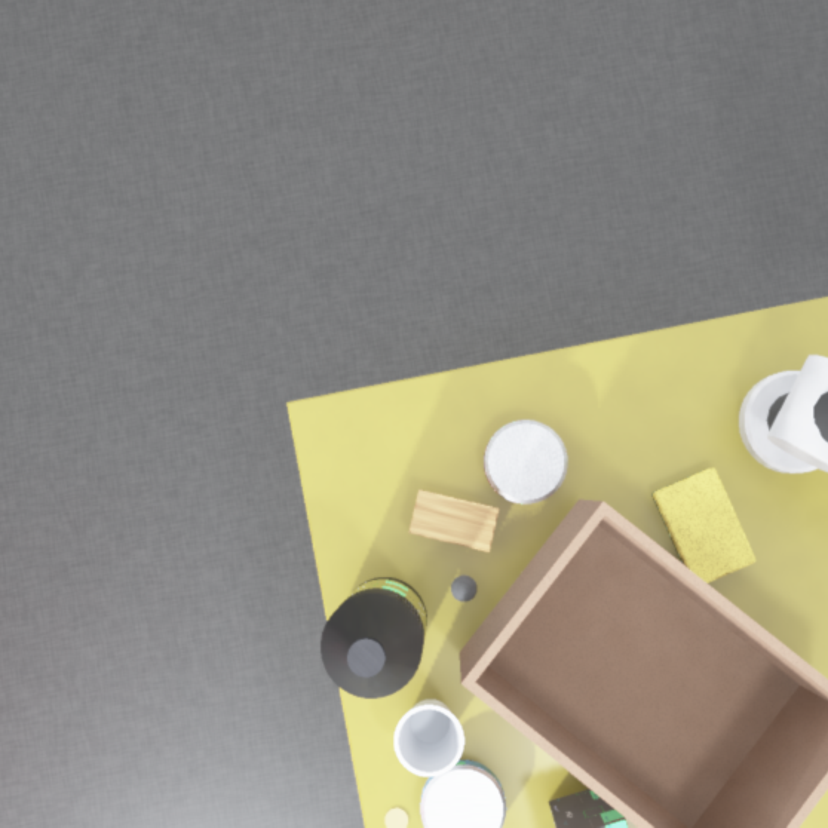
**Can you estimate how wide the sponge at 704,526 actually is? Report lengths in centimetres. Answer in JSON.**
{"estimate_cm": 6.8}

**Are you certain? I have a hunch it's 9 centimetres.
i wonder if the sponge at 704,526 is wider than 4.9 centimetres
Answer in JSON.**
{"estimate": true}

